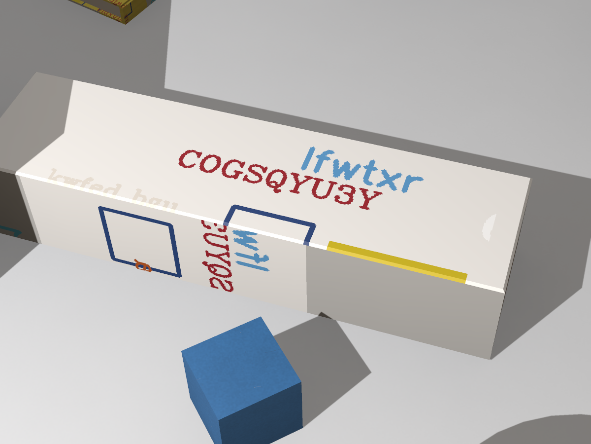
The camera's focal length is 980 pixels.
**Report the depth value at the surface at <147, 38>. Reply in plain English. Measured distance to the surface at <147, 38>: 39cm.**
The distance between the lens and the surface at <147, 38> is 39cm.

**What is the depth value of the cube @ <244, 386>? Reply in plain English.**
The scene depth at the cube @ <244, 386> is 25.4cm.

